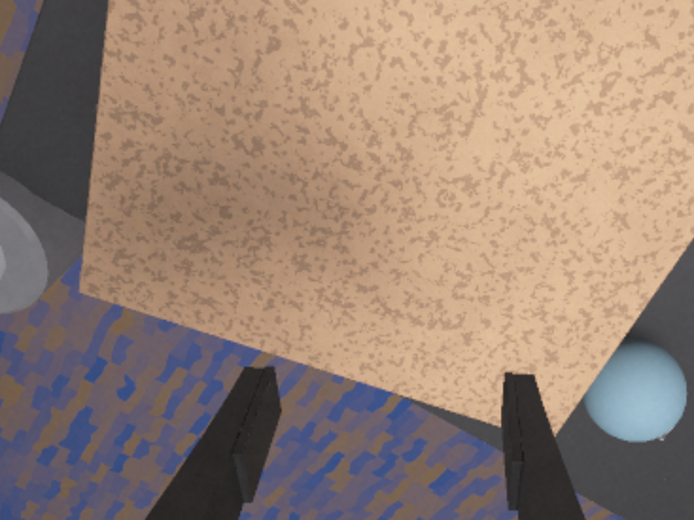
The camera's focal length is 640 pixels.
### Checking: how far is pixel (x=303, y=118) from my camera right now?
Approximately 21.6 cm

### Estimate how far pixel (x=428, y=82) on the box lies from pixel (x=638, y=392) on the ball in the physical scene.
Approximately 20.9 cm

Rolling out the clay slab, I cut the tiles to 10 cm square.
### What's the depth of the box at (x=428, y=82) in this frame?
Approximately 20.2 cm

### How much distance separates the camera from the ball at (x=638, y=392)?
Approximately 31.4 cm

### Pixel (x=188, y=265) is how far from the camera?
Approximately 25.7 cm

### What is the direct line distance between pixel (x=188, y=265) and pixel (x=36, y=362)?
Approximately 148.5 cm

